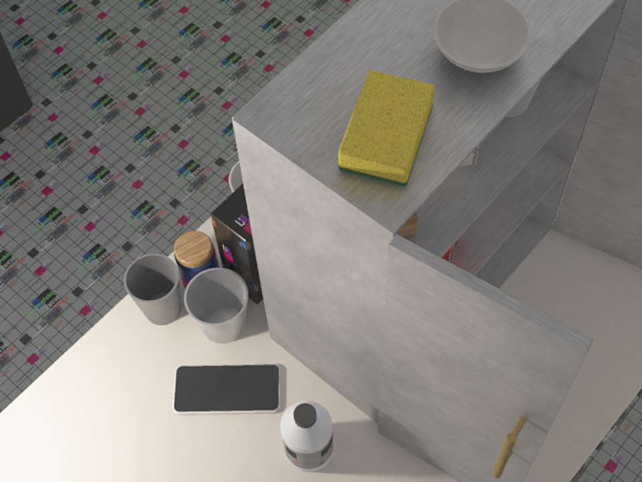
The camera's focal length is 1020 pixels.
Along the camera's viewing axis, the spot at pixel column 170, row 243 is 104.5 in out.
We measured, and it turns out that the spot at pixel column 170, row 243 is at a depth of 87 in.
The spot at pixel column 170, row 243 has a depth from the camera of 87 in.
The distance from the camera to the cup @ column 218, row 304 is 50.4 in.
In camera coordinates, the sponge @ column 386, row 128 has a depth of 32.7 in.
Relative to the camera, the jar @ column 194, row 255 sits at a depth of 48.2 in.
